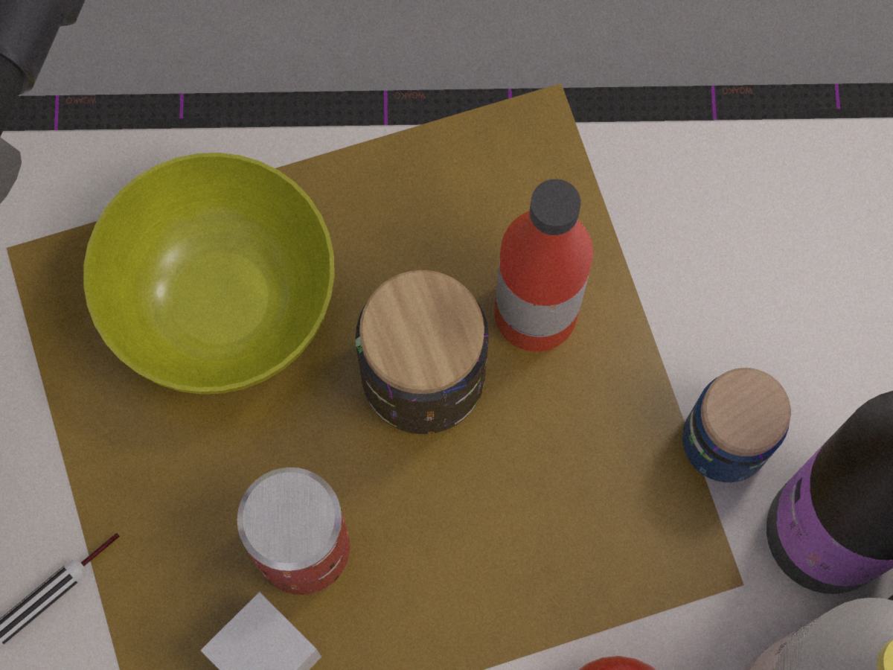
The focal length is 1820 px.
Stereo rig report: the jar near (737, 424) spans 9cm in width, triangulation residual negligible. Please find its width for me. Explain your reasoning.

True size ≈ 9.0 cm (as stated)
So the width is 9.0 cm.
